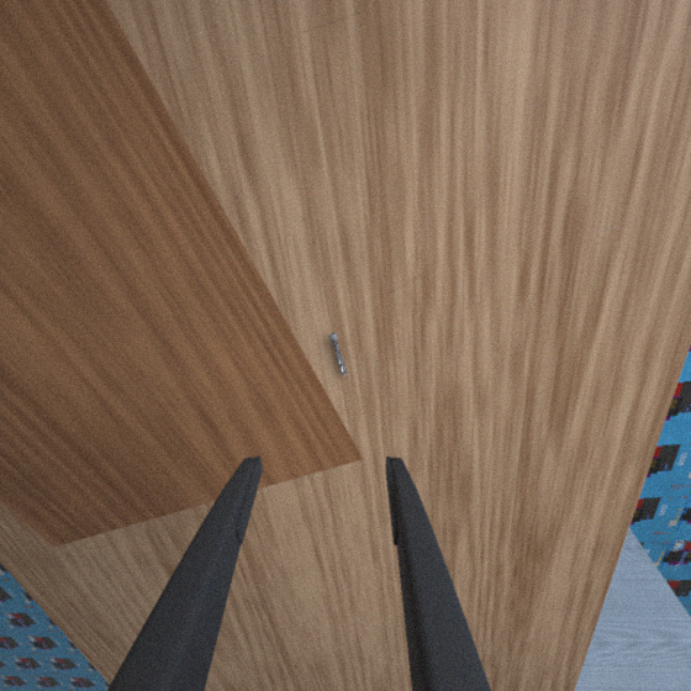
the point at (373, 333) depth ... 19.9 cm
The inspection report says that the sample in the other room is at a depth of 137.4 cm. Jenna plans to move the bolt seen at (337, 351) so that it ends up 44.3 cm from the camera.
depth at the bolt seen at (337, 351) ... 20.1 cm
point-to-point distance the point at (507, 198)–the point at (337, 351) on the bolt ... 11 cm
